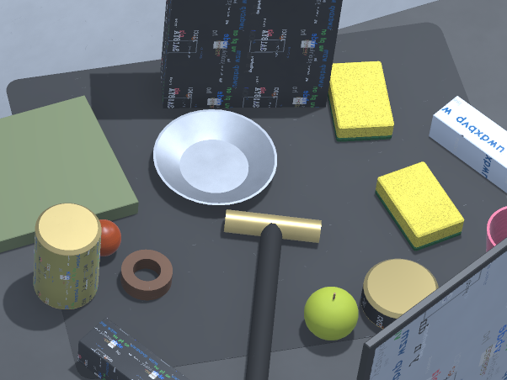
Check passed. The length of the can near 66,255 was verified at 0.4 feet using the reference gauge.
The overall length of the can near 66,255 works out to 0.4 feet.
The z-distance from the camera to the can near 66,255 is 9.8 feet.
